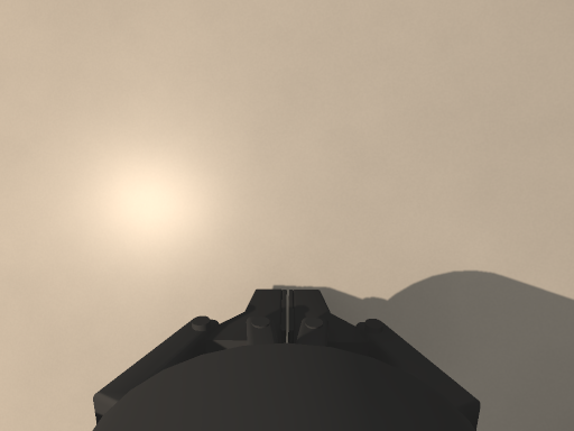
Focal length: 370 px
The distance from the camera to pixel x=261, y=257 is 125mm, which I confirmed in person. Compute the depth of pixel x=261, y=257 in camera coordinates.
125mm
